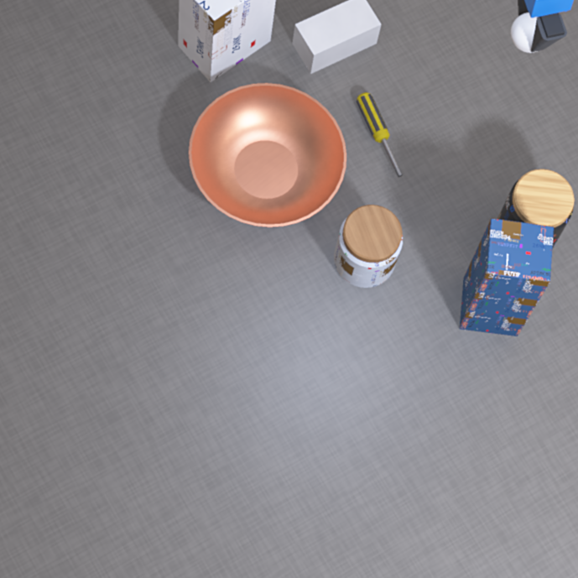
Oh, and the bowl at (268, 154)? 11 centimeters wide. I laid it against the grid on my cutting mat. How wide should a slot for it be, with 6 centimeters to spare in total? 17 centimeters
